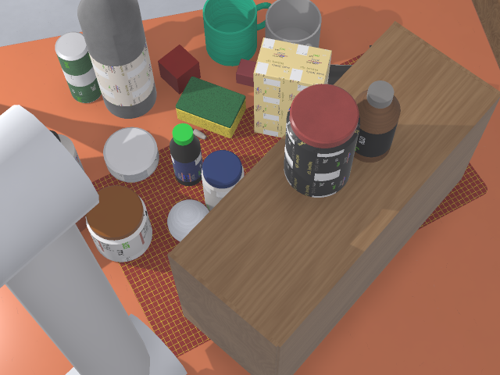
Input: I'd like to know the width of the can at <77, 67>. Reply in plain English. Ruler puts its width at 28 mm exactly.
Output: The can at <77, 67> has a width of 28 mm.
